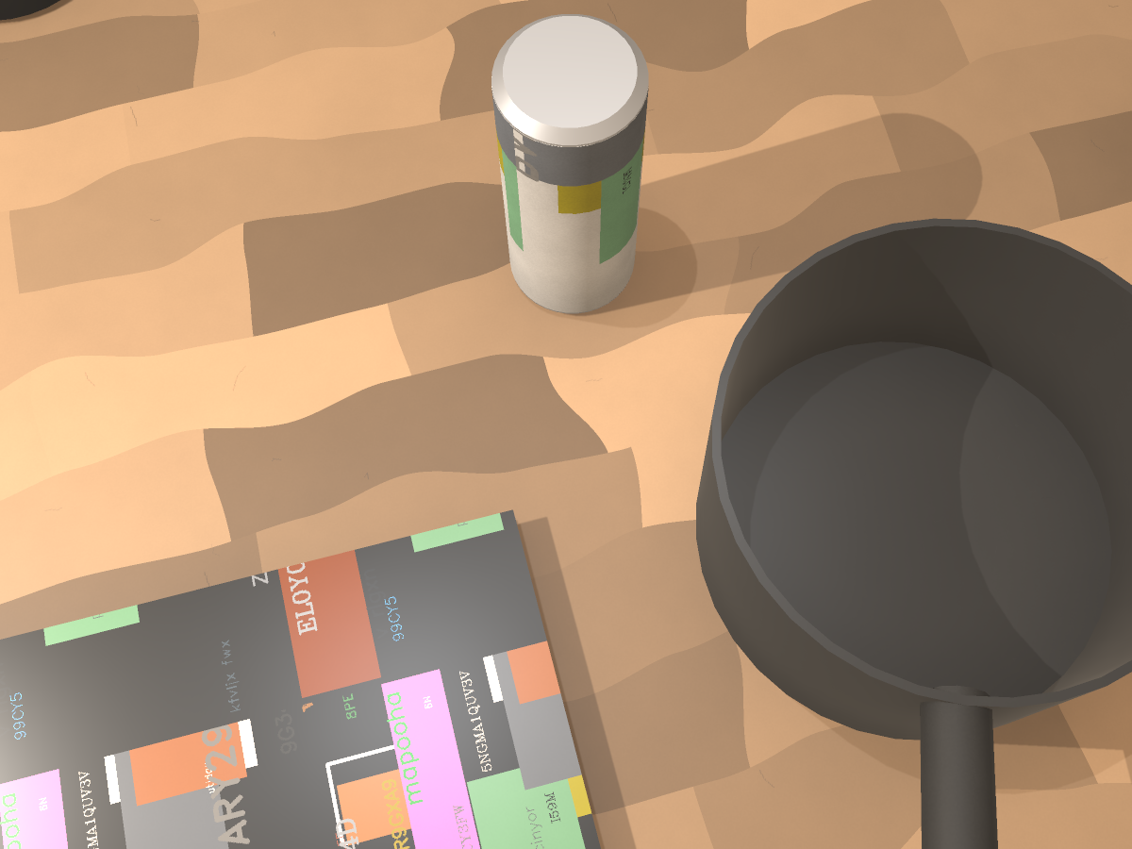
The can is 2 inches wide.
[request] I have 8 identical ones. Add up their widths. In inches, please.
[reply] 16
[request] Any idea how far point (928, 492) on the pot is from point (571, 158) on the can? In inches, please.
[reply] 8
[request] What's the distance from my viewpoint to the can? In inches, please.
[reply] 17.3
